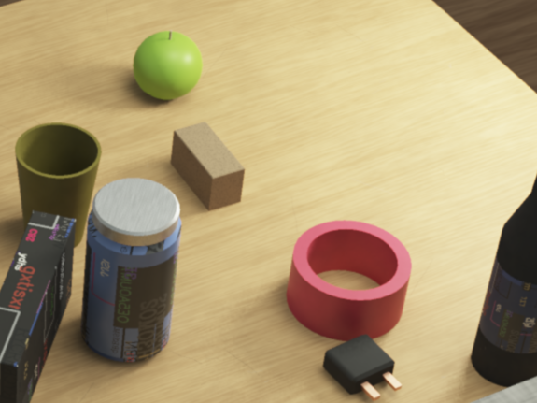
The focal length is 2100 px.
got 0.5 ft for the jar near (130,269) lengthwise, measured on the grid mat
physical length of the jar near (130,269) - 0.5 ft
